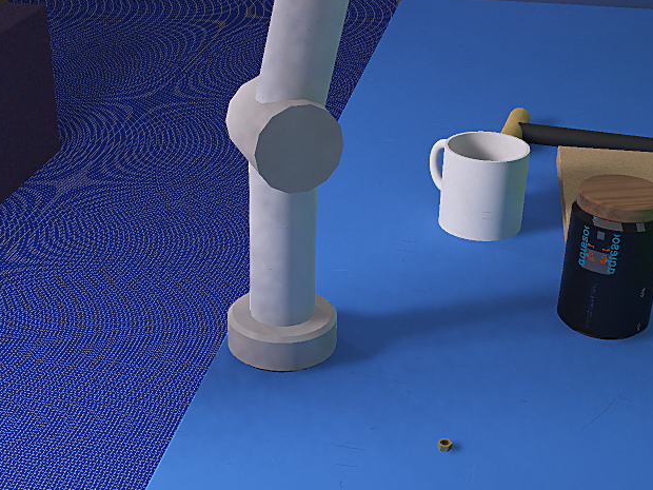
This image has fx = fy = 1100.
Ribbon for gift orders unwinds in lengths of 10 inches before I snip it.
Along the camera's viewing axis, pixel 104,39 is 174 inches out.
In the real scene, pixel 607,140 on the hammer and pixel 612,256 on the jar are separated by 18 inches, point to point.
